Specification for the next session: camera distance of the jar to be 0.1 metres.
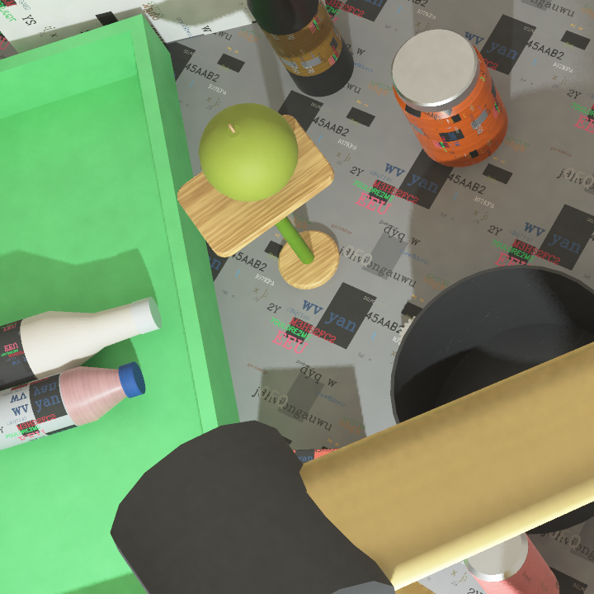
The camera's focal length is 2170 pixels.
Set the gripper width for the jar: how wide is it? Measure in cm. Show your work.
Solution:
Depth ≈ 189.9 cm
Opposite edges: (407, 118), (491, 76)
Span in the image = √((491 - 407)² + (118 - 76)²) = 94 px
Real span = depth · span in the image / focal length = 189.9 · 94 / 2170 = 8.2 cm
